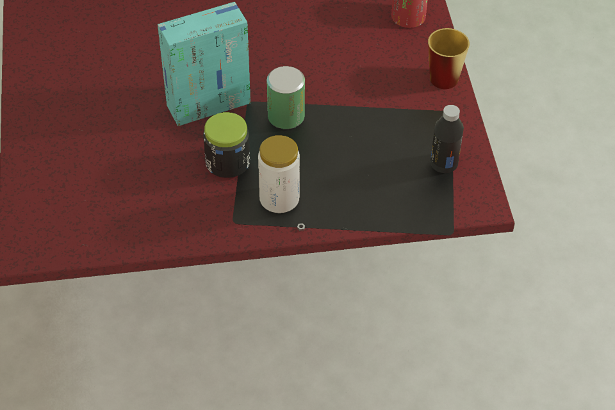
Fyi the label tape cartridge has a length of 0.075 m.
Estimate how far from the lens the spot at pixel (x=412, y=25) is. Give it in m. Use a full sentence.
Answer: The depth at the spot at pixel (x=412, y=25) is 2.7 m.
